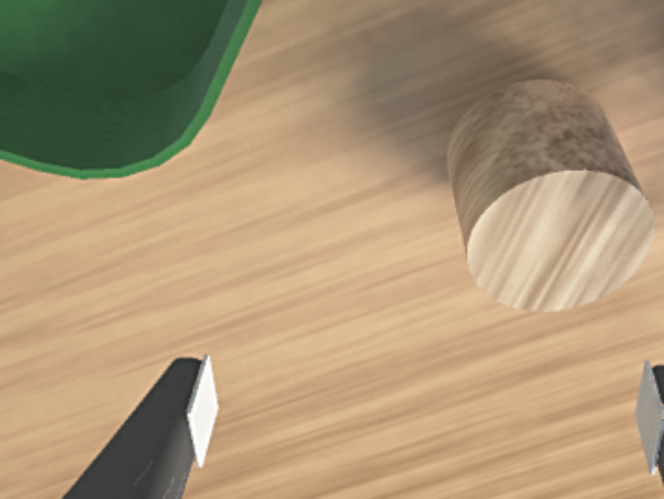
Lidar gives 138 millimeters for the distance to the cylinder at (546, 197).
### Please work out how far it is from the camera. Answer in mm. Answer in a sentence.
The depth at the cylinder at (546, 197) is 138 millimeters.

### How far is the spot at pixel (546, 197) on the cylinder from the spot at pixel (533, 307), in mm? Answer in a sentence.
Taking depth into account, the spot at pixel (546, 197) on the cylinder and the spot at pixel (533, 307) are 25 millimeters apart.

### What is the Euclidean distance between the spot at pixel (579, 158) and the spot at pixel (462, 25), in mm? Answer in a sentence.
Going straight from the spot at pixel (579, 158) to the spot at pixel (462, 25) covers 31 millimeters.

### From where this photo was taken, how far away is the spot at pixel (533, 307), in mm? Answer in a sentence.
The z-distance from the camera to the spot at pixel (533, 307) is 155 millimeters.

